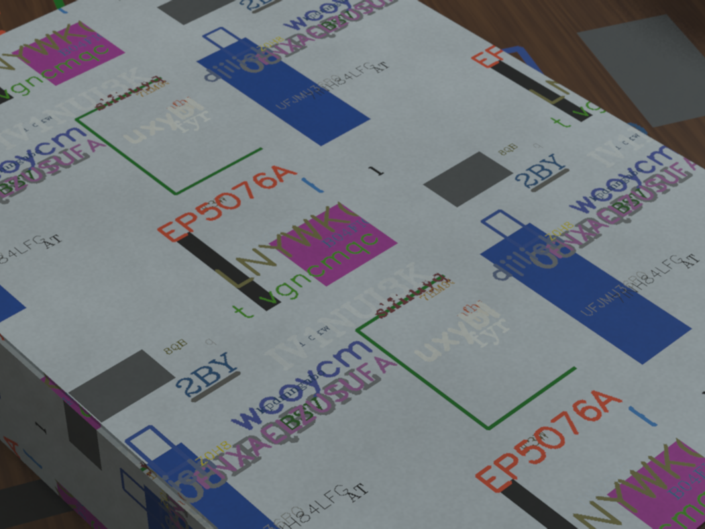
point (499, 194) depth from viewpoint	0.365 m
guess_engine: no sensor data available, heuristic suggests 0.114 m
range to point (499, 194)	0.365 m
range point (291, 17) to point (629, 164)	0.091 m
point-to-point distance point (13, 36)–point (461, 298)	0.132 m
